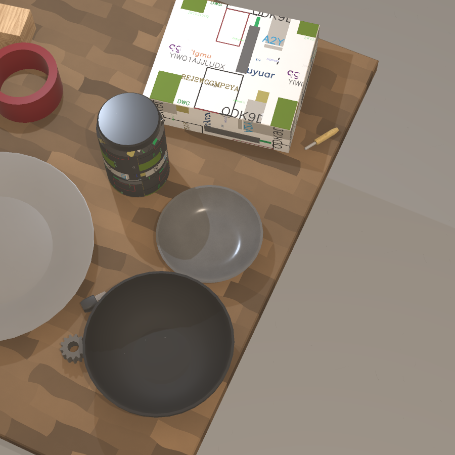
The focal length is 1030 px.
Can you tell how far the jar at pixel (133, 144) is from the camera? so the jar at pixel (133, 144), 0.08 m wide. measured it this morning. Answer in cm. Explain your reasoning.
Physical size ≈ 8.0 cm (given)
Opposite edges: (100, 149), (165, 140)
Apparent size = √((165 - 100)² + (149 - 140)²) = 66 px
Distance from the camera = focal length · physical size / apparent size = 1030 · 8.0 / 66 = 124.8 cm
